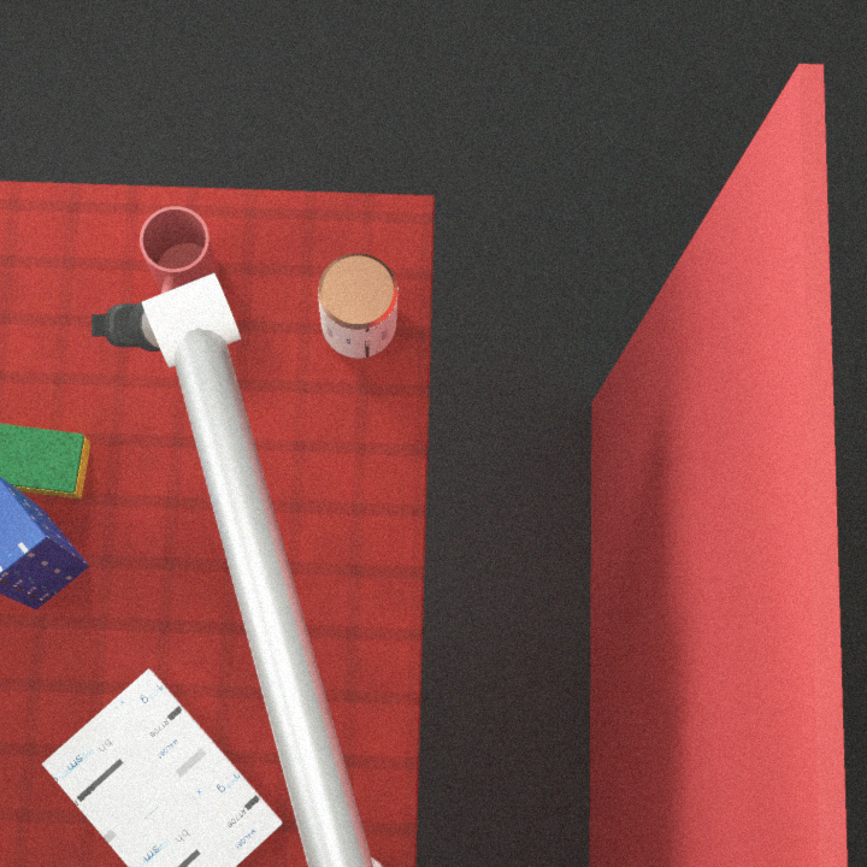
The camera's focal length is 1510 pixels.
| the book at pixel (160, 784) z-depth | 140 centimeters |
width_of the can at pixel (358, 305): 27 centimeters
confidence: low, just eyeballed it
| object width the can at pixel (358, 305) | 7 centimeters |
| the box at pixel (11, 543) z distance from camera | 126 centimeters |
